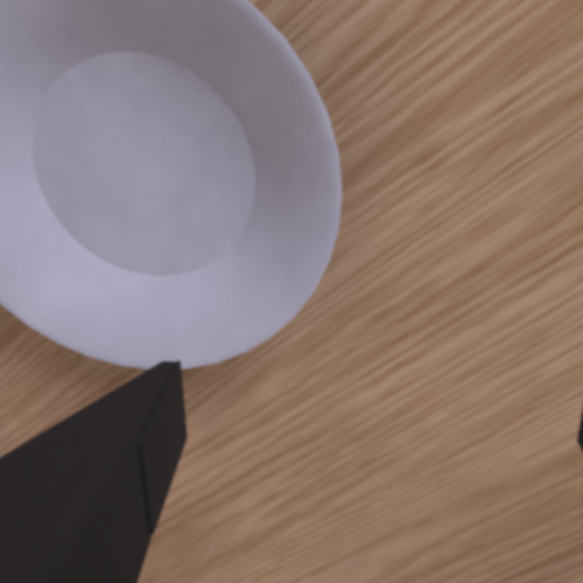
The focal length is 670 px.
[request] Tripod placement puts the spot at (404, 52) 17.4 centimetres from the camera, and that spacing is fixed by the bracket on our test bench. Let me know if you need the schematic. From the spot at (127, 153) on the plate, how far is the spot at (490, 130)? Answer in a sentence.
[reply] It comes to 10.2 centimetres.
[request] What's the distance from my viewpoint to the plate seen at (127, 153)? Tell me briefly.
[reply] 19.5 centimetres from the camera.
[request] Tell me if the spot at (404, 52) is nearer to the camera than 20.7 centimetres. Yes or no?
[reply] yes
